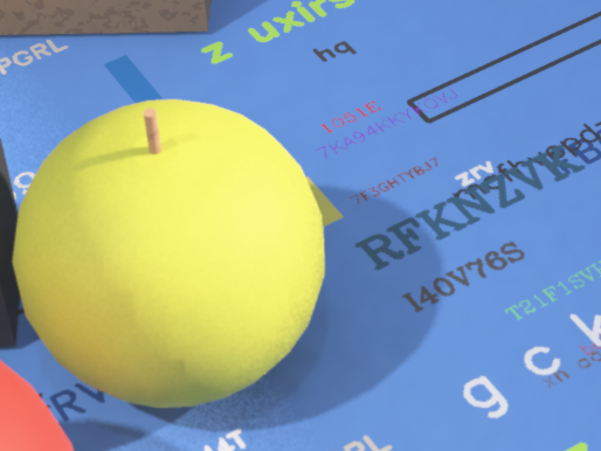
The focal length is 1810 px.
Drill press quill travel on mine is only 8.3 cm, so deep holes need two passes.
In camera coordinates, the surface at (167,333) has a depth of 34.9 cm.
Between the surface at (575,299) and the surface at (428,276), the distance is 3.3 cm.
